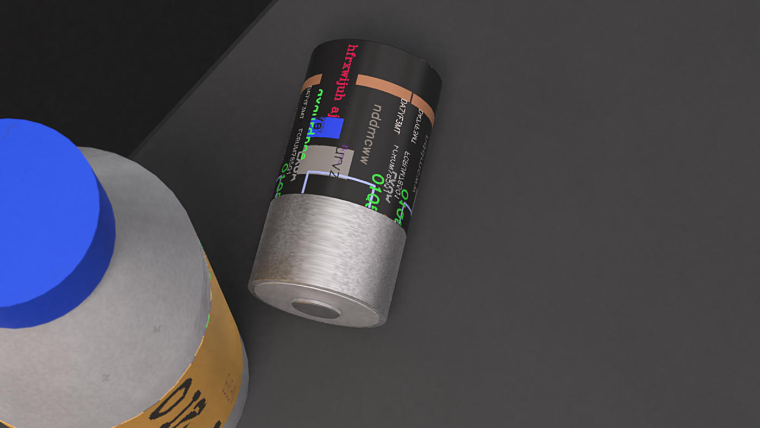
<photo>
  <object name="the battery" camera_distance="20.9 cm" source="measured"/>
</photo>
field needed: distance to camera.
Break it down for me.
Distance ~ 20.9 cm (your figure)
Answer: 20.9 cm
